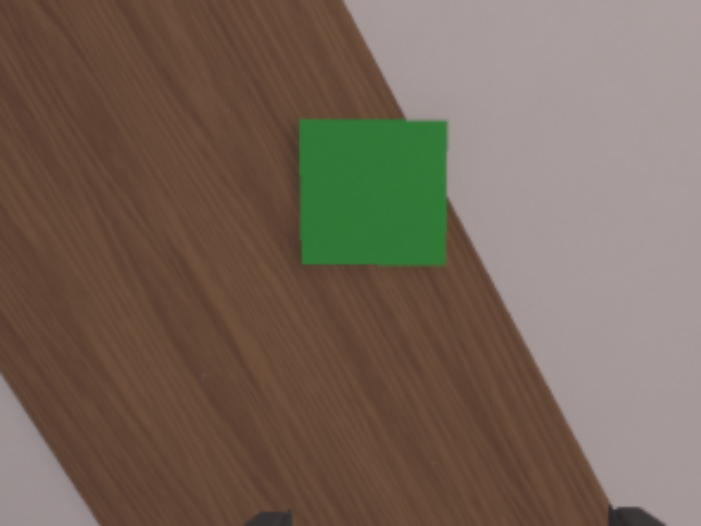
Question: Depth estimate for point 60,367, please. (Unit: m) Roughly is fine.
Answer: 0.47

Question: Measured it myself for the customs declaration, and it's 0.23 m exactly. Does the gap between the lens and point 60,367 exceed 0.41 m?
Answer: No.

